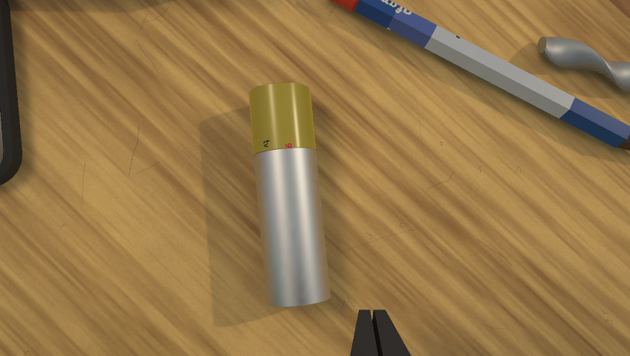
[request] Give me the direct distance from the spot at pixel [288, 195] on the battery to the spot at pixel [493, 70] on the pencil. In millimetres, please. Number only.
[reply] 86
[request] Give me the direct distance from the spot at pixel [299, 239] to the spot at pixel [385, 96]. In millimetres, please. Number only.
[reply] 64
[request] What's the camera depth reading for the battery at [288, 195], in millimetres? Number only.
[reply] 132
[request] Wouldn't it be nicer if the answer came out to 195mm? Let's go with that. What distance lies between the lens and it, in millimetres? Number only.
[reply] 132
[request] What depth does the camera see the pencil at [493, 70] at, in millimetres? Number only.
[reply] 151
